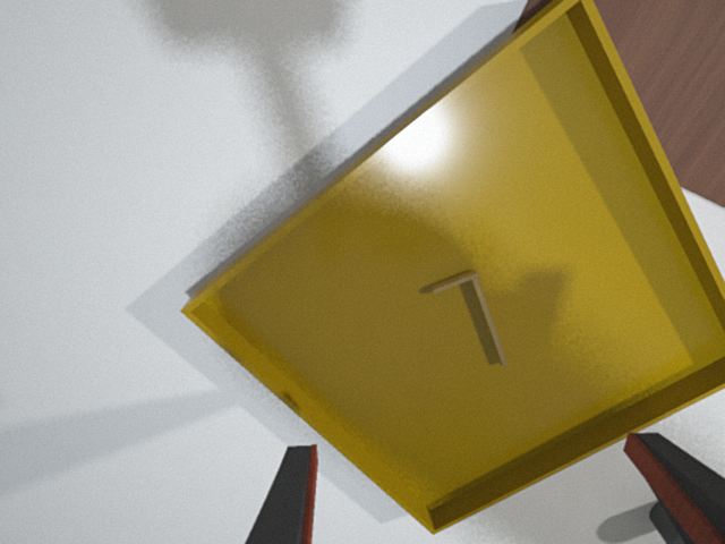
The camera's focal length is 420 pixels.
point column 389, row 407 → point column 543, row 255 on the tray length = 10.4 centimeters.
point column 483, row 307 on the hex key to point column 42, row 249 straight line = 19.1 centimeters.
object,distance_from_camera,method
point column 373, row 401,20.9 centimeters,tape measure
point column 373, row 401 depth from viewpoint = 20.9 centimeters.
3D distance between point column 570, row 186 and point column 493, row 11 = 7.1 centimeters.
